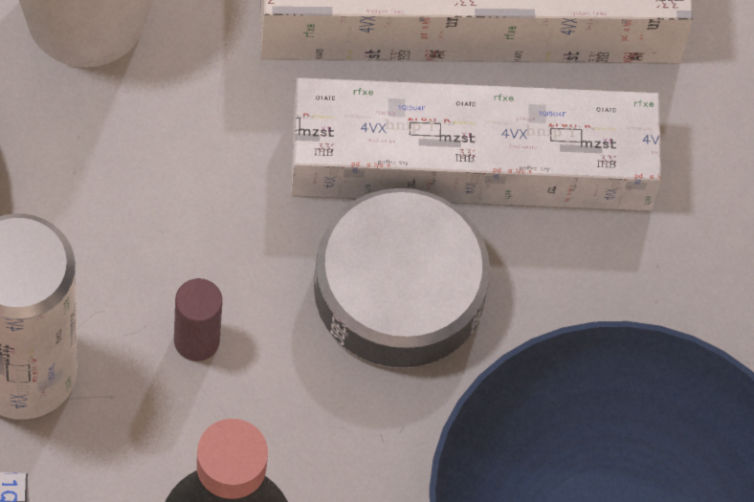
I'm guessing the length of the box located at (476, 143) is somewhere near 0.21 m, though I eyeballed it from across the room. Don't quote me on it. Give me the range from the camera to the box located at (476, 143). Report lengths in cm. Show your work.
Actual size: about 18.2 cm
Endpoints: (292, 136), (660, 152)
Apparent size = sqrt((660 - 292)^2 + (152 - 136)^2) = 368 px
Focal length: about 3950 px
Depth = focal length * actual size / apparent size = 3950 * 18.2 / 368 = 195.4 cm
